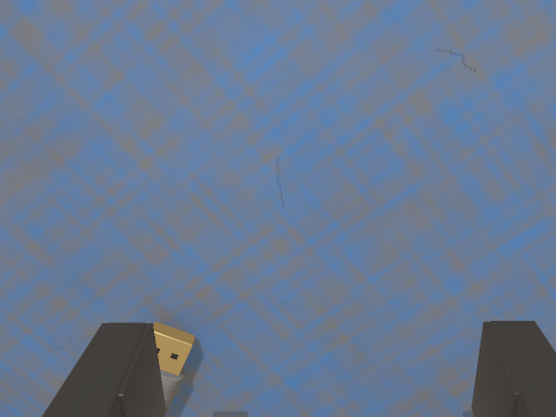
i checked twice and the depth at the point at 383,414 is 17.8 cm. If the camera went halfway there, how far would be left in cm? 8.9
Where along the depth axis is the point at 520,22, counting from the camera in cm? 12.7
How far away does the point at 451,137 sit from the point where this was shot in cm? 13.9
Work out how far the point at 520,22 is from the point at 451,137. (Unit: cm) 2.9
